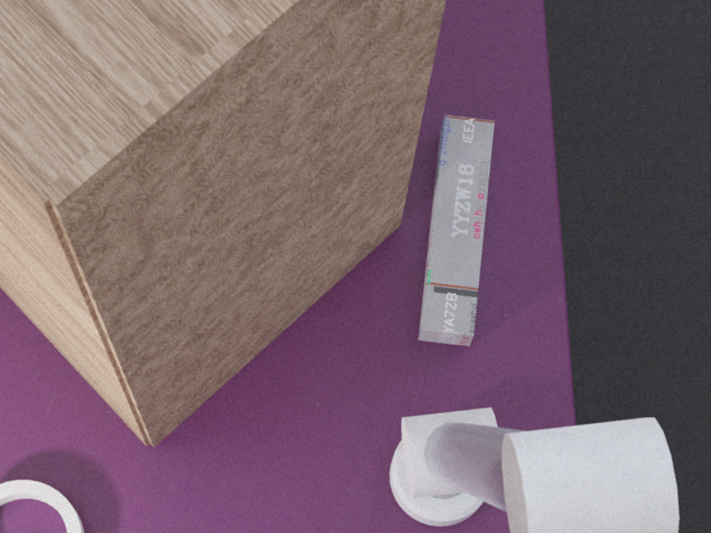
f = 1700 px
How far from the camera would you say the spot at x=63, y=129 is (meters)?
0.809 m
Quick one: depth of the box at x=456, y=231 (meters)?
1.409 m
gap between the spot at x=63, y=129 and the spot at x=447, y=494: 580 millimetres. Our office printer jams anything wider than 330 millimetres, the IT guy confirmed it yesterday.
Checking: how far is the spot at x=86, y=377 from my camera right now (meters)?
1.31 m
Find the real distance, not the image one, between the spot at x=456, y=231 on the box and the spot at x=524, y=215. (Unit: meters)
0.074 m
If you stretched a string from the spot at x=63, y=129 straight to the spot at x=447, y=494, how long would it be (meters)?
0.58 m
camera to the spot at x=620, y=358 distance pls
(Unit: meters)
2.176 m
